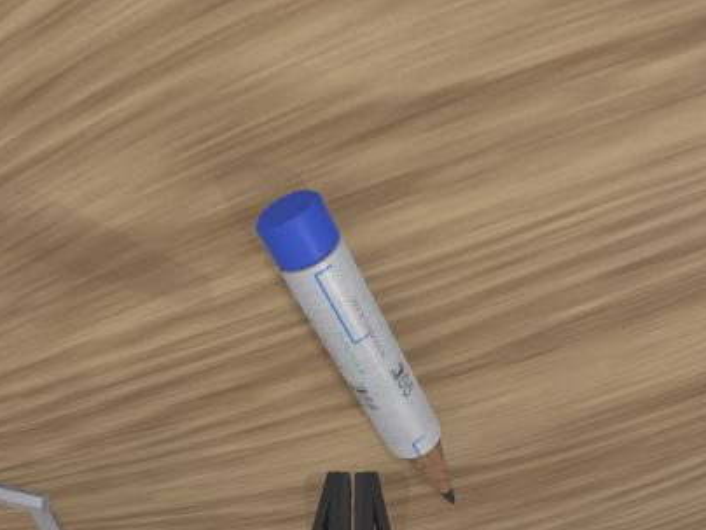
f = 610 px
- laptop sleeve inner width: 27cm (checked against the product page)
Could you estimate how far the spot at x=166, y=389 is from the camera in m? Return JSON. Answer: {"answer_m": 0.182}
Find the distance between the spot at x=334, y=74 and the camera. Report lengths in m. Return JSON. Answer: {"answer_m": 0.127}
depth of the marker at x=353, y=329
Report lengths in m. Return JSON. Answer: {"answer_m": 0.145}
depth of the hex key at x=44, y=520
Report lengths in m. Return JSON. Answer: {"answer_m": 0.222}
